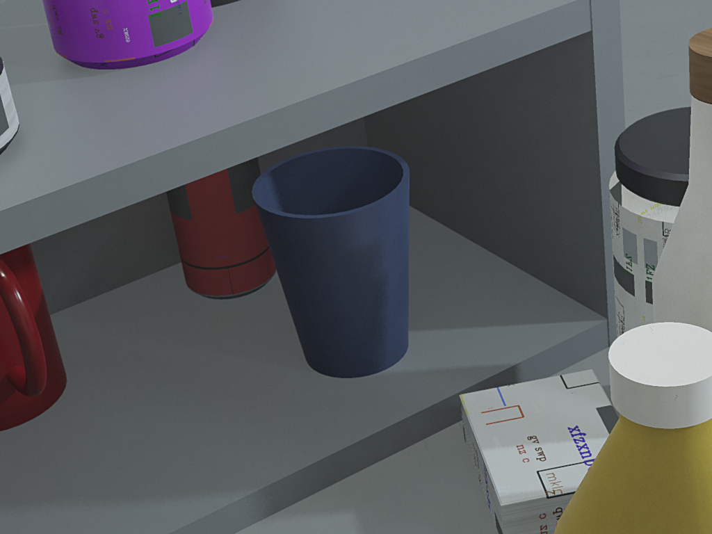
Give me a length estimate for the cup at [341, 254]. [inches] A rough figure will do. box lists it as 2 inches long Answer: 2
